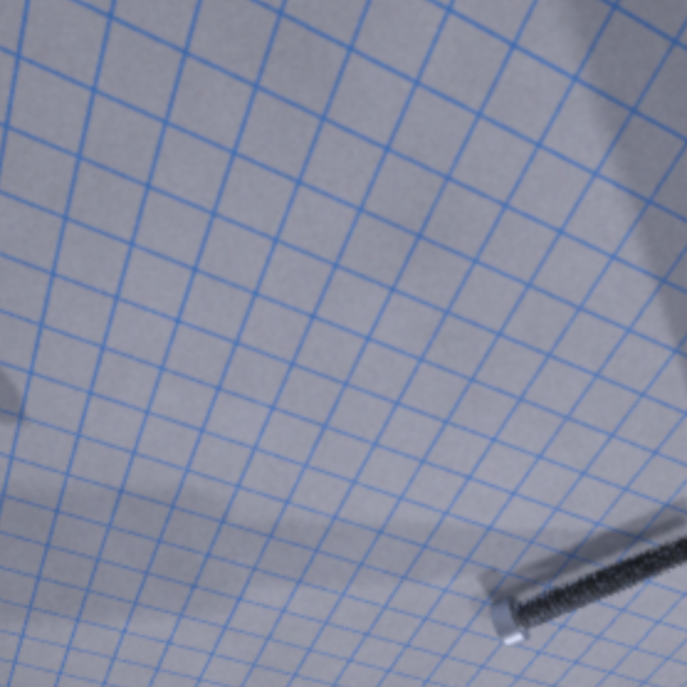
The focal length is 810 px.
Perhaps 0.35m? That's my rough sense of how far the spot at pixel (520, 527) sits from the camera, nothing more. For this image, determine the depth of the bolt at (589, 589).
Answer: About 0.143m from the camera.
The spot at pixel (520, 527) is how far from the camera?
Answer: Close to 0.144m.
